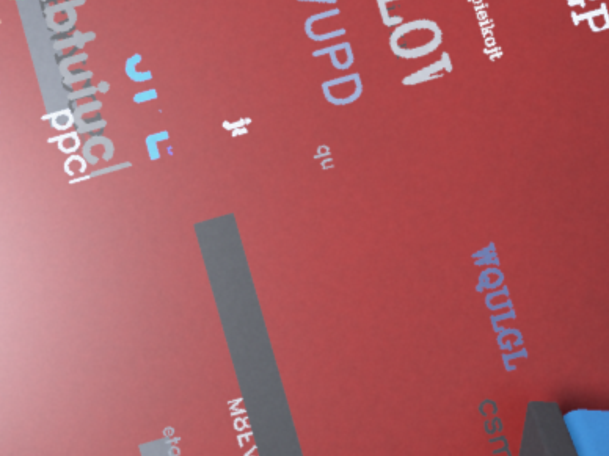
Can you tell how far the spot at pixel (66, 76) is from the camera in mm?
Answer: ~94 mm.
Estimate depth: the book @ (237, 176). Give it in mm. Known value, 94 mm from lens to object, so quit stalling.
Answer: 94 mm.
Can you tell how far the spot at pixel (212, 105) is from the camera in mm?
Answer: ~94 mm.
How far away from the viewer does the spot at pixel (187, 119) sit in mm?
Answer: ~94 mm.
